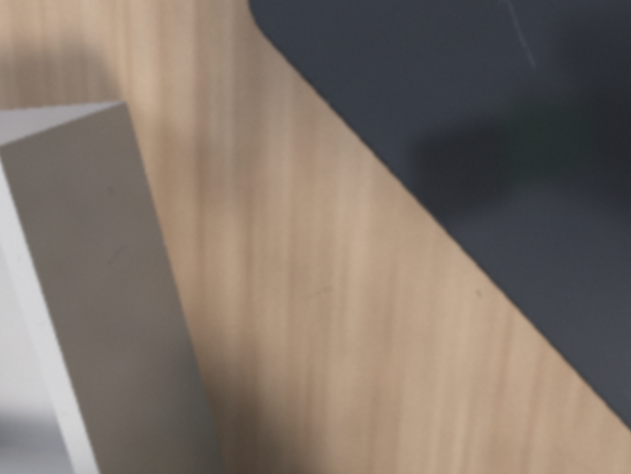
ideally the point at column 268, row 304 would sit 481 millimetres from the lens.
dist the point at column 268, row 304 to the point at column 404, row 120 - 63 millimetres.
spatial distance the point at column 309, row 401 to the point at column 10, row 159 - 80 millimetres.
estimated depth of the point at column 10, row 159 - 184 millimetres.
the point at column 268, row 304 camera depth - 207 millimetres.
